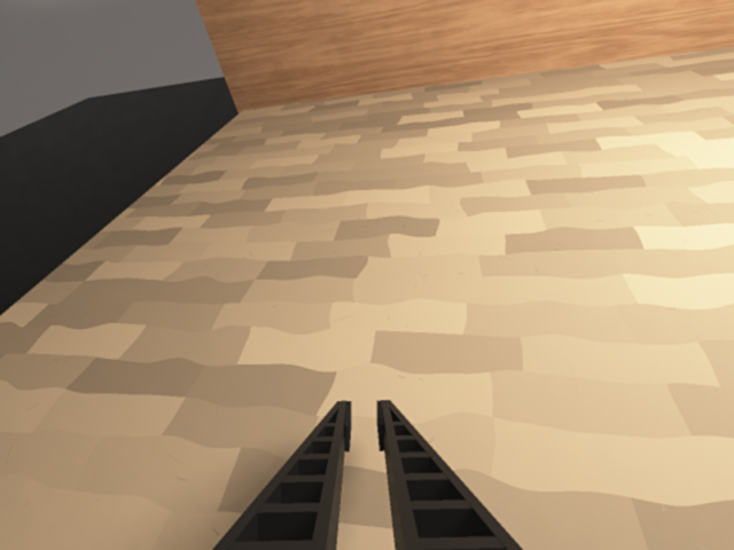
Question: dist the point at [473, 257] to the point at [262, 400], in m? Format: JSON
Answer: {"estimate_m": 0.166}

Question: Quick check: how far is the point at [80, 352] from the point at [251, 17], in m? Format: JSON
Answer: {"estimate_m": 0.543}

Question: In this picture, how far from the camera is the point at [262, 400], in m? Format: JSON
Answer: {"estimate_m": 0.195}

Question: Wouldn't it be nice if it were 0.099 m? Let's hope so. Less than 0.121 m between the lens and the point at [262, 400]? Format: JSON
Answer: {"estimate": false}

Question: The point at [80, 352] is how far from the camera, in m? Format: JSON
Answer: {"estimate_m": 0.247}

